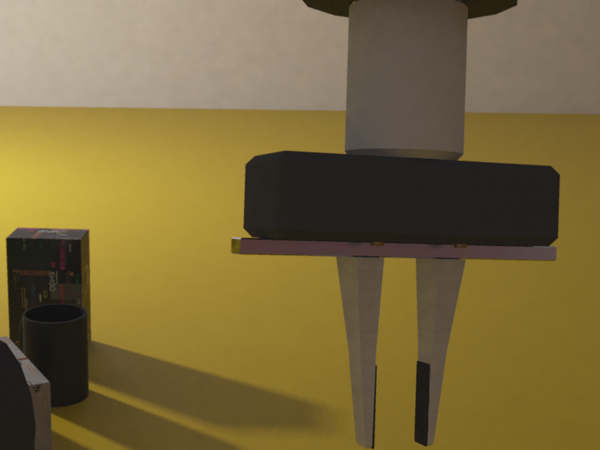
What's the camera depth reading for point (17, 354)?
1191mm.
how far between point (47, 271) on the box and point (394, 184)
1132mm.
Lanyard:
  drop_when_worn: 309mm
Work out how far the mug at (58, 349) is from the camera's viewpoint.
1268mm.
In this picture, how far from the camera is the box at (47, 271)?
1436mm.
